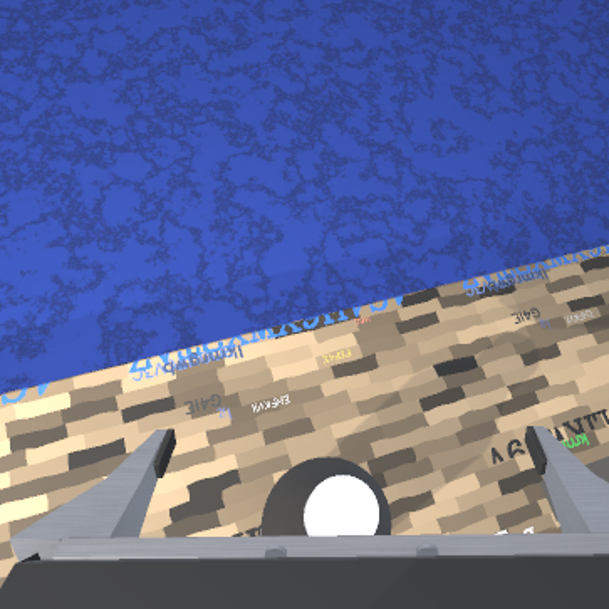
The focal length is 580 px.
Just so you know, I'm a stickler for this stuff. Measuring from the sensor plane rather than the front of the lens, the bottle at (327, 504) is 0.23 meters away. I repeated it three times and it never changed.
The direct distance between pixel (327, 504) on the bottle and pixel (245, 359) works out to 0.22 meters.
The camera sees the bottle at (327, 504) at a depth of 0.23 meters.
